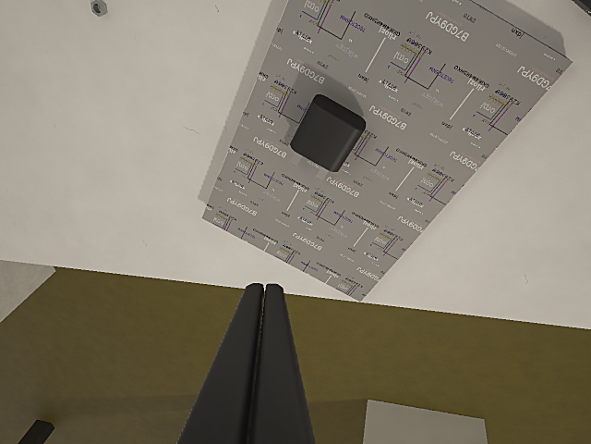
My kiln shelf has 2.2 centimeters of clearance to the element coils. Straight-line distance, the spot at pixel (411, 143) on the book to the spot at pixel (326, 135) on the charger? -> Just about 6.3 centimeters.
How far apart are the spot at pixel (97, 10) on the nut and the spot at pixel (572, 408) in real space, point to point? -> Approximately 197.5 centimeters.
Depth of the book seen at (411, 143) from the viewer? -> About 29 centimeters.
